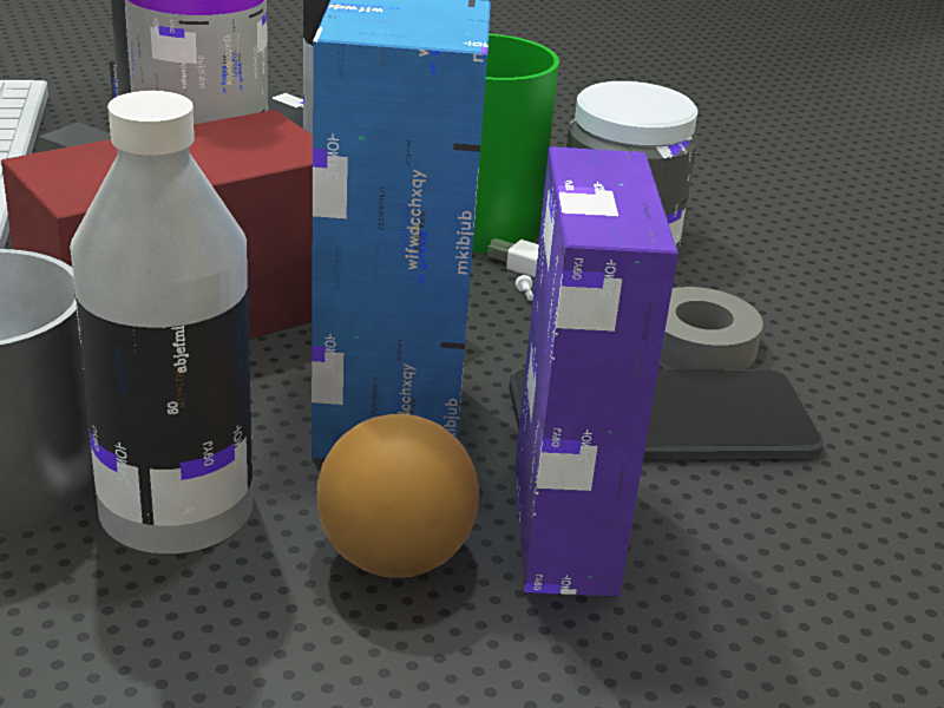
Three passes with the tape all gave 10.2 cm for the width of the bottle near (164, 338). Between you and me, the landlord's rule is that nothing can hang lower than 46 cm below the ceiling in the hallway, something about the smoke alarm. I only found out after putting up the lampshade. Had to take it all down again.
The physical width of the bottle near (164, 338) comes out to 10.2 cm.
